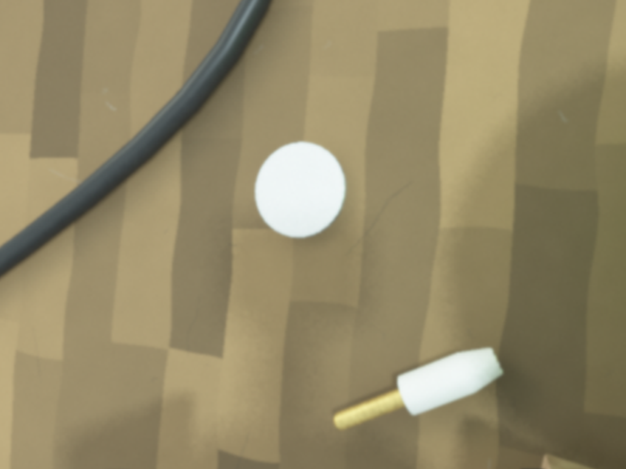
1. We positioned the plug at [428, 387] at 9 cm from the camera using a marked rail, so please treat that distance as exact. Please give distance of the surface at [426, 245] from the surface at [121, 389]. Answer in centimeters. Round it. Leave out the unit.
8
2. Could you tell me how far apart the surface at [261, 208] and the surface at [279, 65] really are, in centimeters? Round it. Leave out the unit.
3
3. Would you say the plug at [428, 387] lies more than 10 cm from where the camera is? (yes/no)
No.
